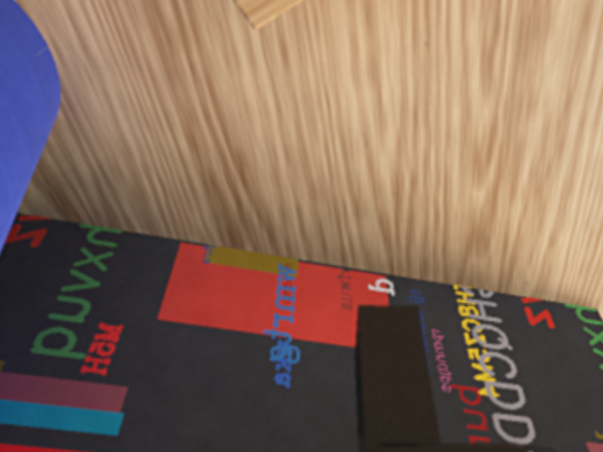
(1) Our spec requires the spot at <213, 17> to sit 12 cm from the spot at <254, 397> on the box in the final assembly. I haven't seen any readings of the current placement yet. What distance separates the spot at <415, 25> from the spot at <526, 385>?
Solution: Roughly 12 cm in a straight line.
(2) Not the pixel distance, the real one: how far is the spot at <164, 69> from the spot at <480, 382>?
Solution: Close to 13.6 cm.
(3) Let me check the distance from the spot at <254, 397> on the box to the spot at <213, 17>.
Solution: It comes to 10.4 cm.
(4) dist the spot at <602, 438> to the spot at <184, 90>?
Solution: They're about 16.6 cm apart.
